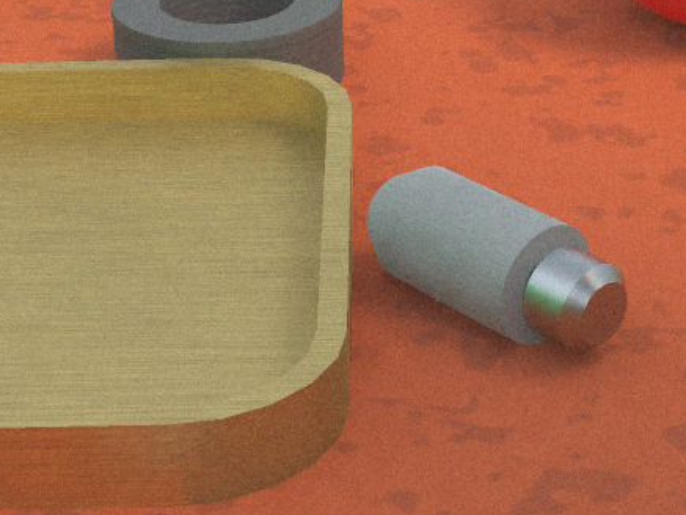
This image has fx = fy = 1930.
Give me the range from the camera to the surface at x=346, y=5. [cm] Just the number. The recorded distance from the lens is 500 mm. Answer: 50
